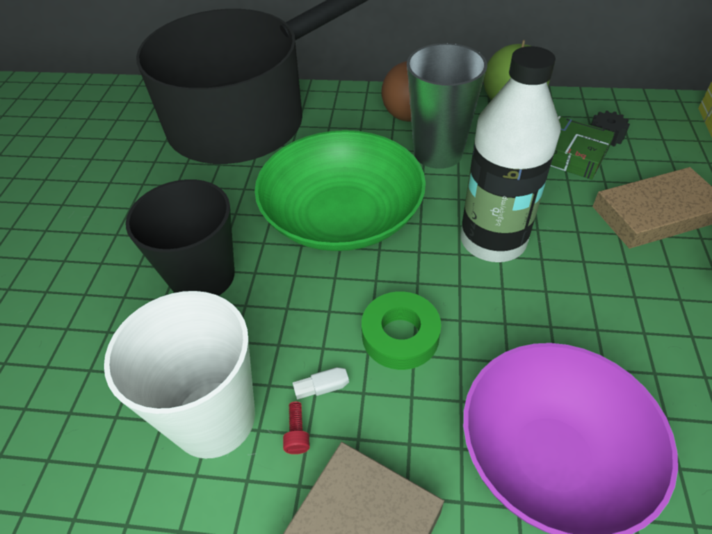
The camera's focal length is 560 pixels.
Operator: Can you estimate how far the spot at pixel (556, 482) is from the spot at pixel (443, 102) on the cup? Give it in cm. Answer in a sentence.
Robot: A straight line from the spot at pixel (443, 102) on the cup to the spot at pixel (556, 482) would be 34.2 cm long.
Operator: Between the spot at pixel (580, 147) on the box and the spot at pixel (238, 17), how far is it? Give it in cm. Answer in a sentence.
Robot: Between the spot at pixel (580, 147) on the box and the spot at pixel (238, 17), the distance is 41.8 cm.
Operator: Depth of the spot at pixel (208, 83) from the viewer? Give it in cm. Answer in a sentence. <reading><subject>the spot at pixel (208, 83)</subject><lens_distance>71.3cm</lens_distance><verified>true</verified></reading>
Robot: The z-distance from the camera to the spot at pixel (208, 83) is 71.3 cm.
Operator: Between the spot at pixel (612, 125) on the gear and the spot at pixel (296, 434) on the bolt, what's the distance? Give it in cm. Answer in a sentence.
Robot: Measured in 3D, the distance from the spot at pixel (612, 125) on the gear to the spot at pixel (296, 434) on the bolt is 47.1 cm.
